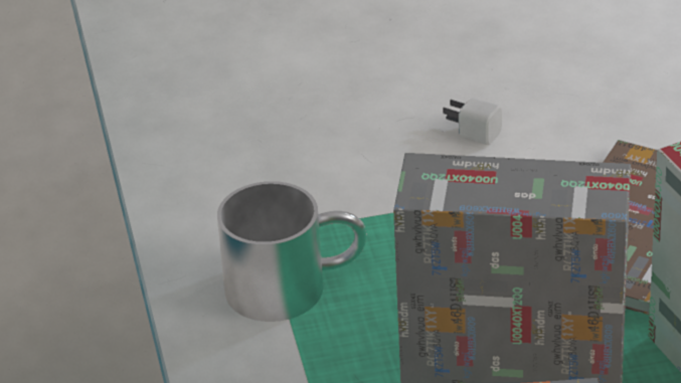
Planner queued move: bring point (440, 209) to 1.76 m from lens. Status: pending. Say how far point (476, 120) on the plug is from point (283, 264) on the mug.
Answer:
0.27 m
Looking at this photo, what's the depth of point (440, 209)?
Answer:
1.56 m
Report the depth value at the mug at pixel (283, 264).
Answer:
1.78 m
